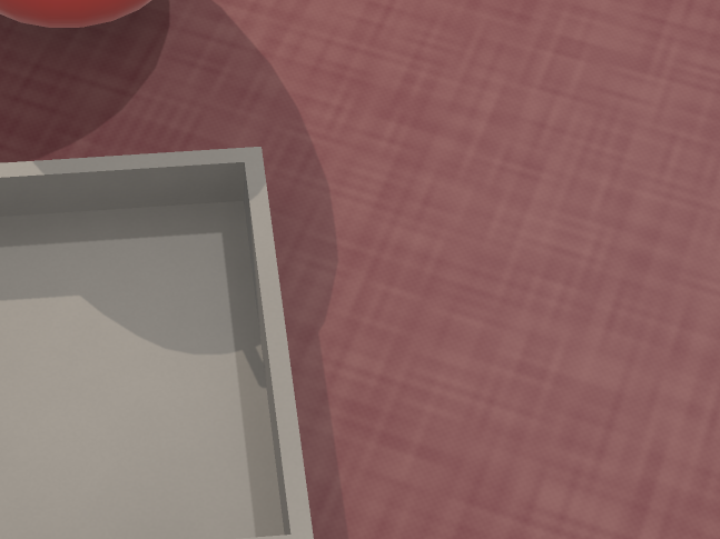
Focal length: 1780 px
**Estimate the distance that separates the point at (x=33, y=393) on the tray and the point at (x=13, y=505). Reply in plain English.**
Somewhere around 1 inch.

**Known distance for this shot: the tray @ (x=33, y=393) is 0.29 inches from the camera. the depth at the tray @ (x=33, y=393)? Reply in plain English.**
That 0.29 inches doesn't fit this picture. I'd estimate 14.4 inches.

